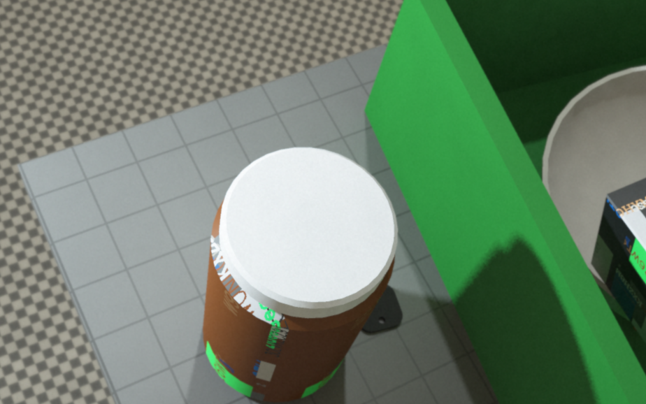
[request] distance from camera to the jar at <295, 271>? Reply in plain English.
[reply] In camera coordinates, the jar at <295, 271> has a depth of 33 cm.
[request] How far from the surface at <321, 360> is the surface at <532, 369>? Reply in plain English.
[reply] In the real scene, the surface at <532, 369> and the surface at <321, 360> are separated by 11 cm, point to point.
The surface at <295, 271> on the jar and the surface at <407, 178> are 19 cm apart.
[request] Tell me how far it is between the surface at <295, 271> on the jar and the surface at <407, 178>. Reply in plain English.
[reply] Measured point to point, the surface at <295, 271> on the jar and the surface at <407, 178> are 19 cm apart.
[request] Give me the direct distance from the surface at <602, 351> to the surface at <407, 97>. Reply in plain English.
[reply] The vector from the surface at <602, 351> to the surface at <407, 97> has a length of 18 cm.
